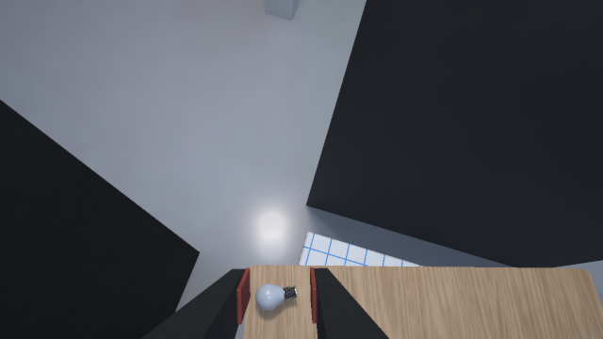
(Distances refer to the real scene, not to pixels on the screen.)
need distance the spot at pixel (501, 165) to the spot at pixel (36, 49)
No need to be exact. 187 centimetres
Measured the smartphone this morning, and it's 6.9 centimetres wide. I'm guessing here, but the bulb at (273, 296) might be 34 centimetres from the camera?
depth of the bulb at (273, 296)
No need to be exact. 32 centimetres
